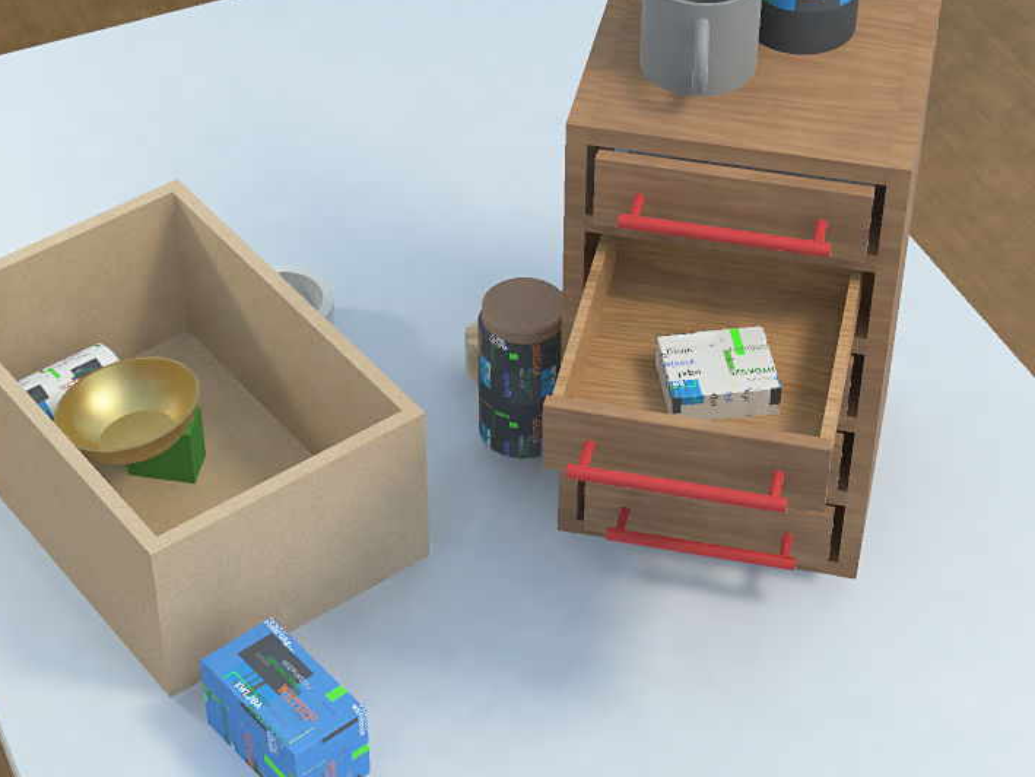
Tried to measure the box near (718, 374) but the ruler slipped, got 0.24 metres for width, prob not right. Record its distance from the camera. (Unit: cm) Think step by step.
Physical size ≈ 8.7 cm
Edges: (660, 380), (775, 369)
Apparent size = √((775 − 660)² + (380 − 369)²) = 116 px
Focal length ≈ 2570 px
Distance from the camera = focal length × physical size ÷ apparent size = 2570 × 8.7 ÷ 116 = 192.7 cm
